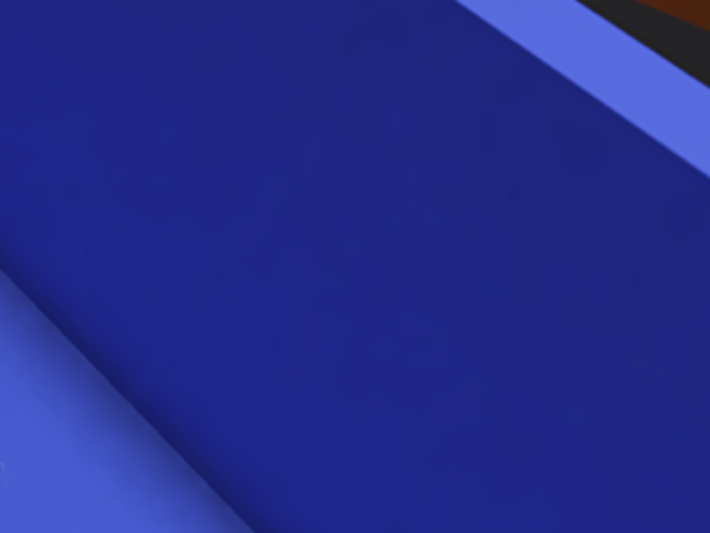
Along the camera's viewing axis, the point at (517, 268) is 26 cm out.
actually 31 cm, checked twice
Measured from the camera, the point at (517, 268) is 31 cm away.
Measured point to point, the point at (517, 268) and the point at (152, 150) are 8.2 cm apart.
